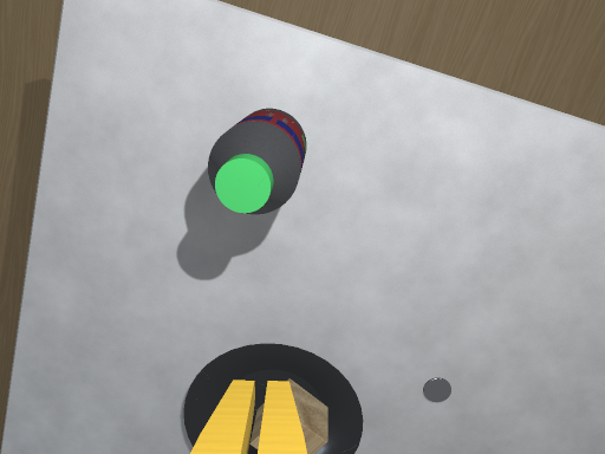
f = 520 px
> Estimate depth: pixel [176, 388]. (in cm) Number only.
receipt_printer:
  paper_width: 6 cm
47
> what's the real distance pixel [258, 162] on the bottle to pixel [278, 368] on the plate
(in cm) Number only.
24
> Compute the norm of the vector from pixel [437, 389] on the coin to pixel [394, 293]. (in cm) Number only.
10
